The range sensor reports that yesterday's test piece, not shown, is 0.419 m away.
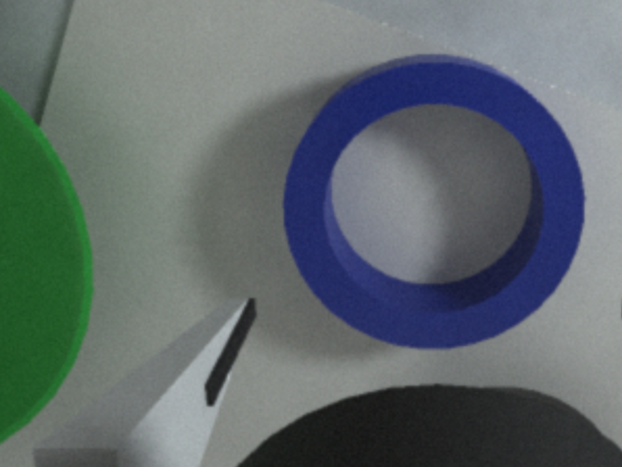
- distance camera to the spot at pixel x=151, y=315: 0.297 m
